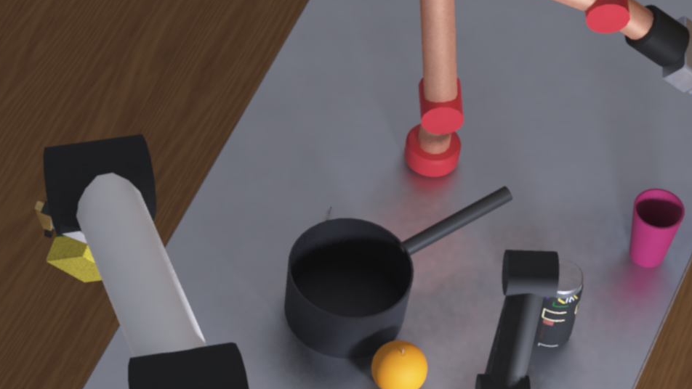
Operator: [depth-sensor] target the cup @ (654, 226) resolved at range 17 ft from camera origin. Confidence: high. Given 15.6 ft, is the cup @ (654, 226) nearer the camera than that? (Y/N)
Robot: N
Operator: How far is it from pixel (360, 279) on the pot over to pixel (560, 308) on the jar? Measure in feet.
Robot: 1.1 ft
